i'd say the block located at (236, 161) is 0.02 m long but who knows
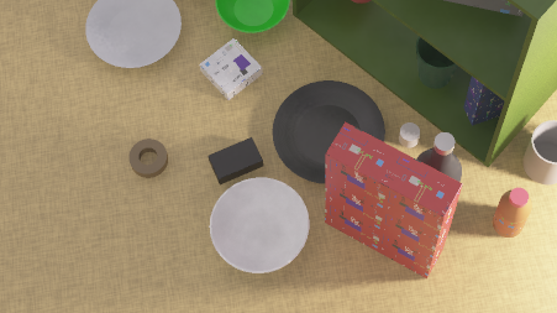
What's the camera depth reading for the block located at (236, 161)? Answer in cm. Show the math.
True span ≈ 8.2 cm
Edges: (214, 170), (258, 151)
Span in the image = √((258 − 214)² + (170 − 151)²) = 48 px
Focal length ≈ 1150 px
Depth = focal length × true span ÷ span in the image = 1150 × 8.2 ÷ 48 = 196.5 cm
